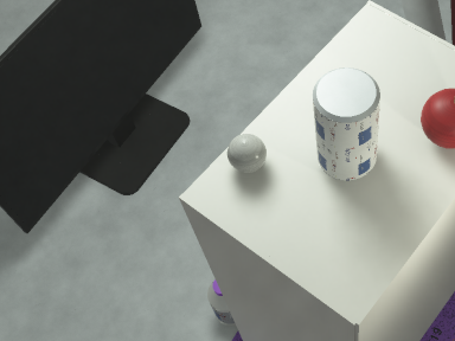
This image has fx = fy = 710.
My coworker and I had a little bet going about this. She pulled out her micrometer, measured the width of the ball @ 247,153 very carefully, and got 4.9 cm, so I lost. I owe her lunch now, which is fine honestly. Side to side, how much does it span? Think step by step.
Physical span ~ 4.9 cm (from the question)
No estimate is needed, so the answer is 4.9 cm.
